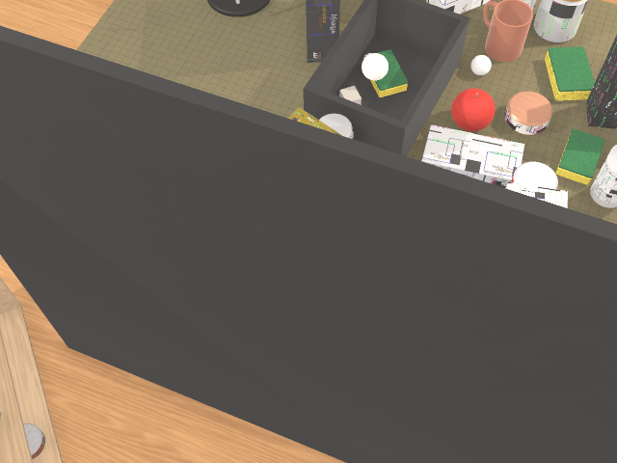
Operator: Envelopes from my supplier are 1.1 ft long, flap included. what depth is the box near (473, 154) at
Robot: 4.7 ft
